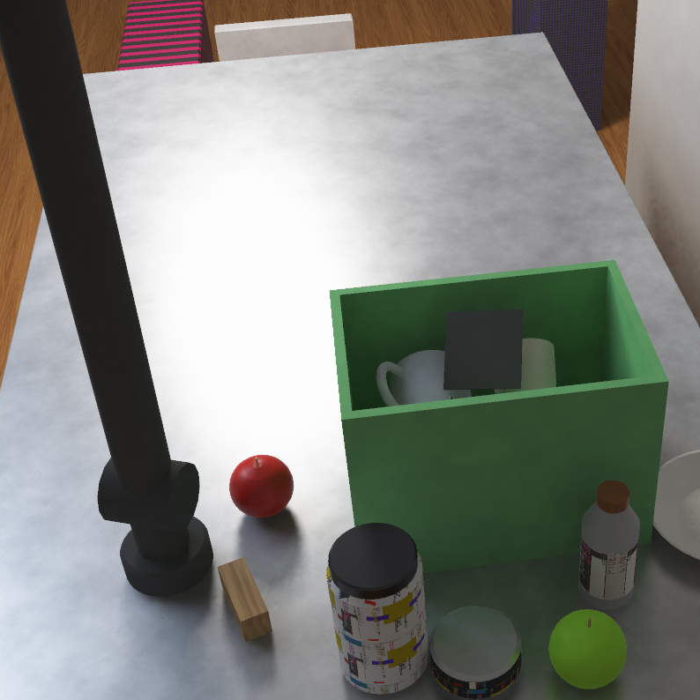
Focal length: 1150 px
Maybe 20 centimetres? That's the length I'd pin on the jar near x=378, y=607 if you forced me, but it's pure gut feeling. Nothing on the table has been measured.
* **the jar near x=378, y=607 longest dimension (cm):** 16.2
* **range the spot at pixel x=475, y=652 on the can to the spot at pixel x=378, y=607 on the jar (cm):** 12.5
